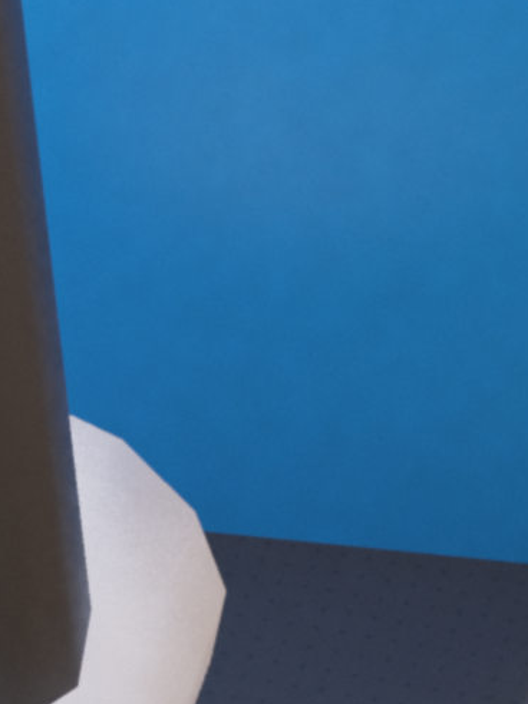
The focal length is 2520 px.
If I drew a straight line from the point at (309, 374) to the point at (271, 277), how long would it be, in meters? ~0.04 m
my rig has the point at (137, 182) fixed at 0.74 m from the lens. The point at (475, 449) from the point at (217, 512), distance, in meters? I get 0.09 m.
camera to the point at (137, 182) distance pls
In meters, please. The stated value is 0.74 m.
